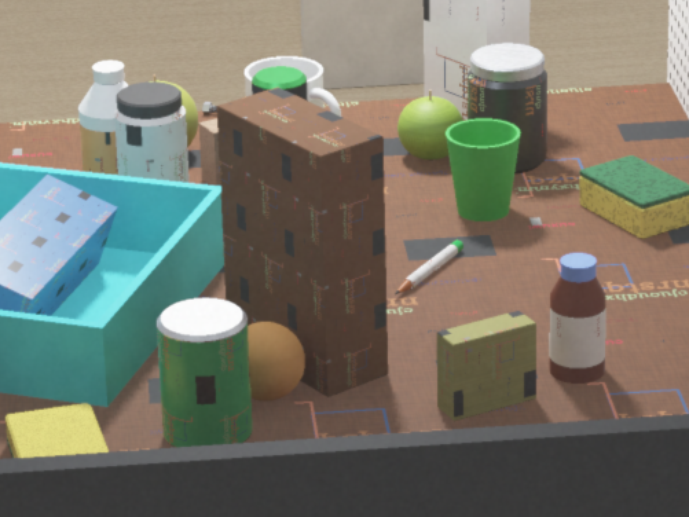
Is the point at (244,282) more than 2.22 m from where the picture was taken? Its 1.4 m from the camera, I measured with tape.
no
